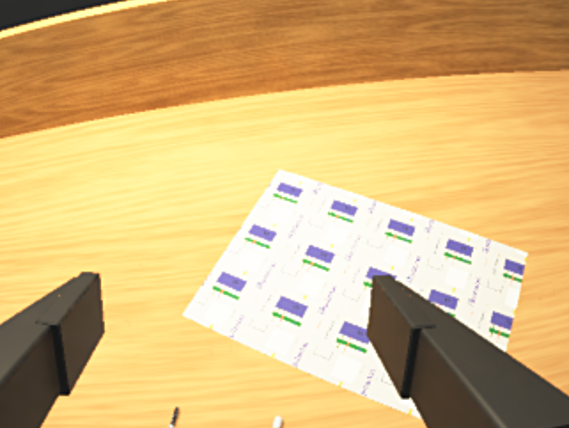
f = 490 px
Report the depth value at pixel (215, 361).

432 mm

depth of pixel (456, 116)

627 mm

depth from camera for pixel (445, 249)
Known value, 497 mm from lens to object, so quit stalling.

497 mm

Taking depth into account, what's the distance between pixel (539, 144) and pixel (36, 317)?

638 mm

